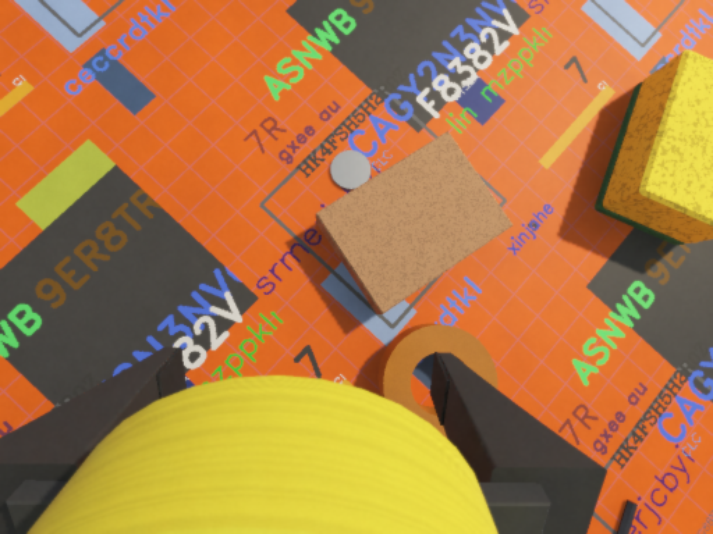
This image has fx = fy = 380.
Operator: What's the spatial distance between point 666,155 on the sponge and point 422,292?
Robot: around 14.6 cm
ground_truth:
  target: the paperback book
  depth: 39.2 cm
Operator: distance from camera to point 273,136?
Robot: around 22.2 cm
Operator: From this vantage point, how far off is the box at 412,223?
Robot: around 19.9 cm
